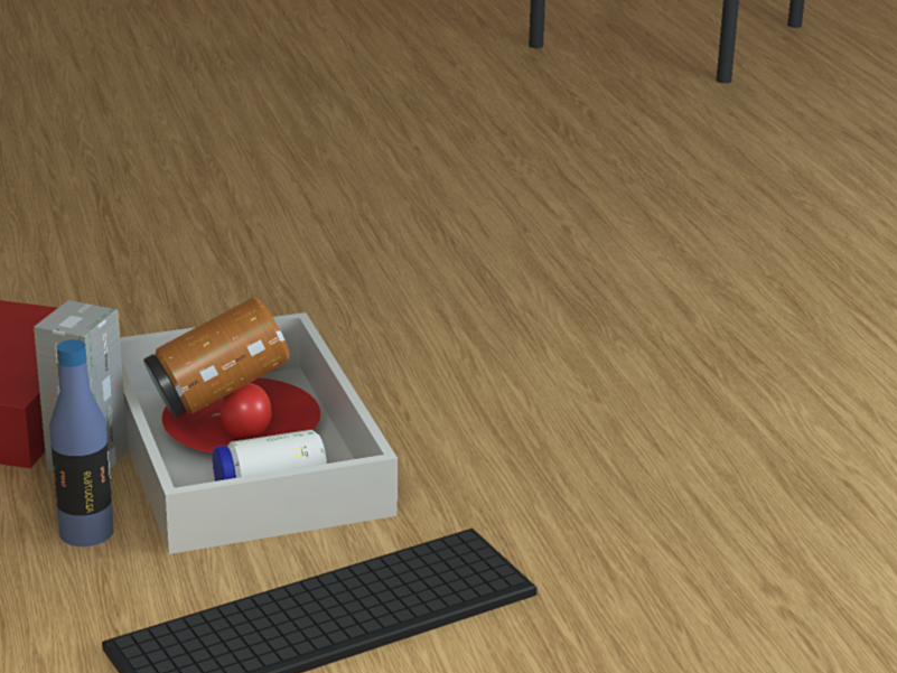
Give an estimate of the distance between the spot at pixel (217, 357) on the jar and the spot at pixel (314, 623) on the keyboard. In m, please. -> 0.4
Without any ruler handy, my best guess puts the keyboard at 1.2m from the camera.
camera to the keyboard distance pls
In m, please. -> 1.9
